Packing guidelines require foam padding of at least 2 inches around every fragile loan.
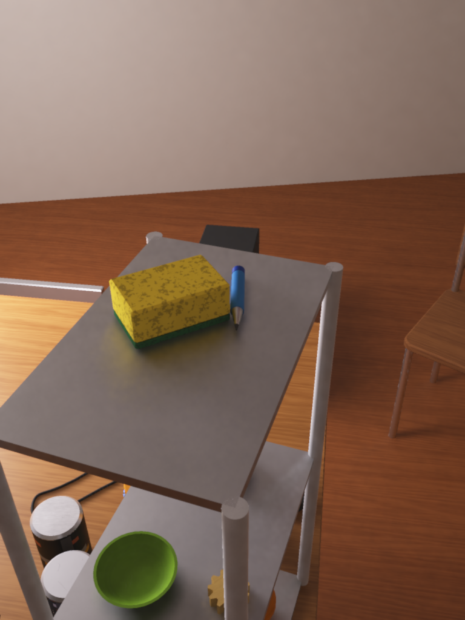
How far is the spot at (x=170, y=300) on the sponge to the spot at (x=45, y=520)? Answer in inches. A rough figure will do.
Straight line: 21 inches.
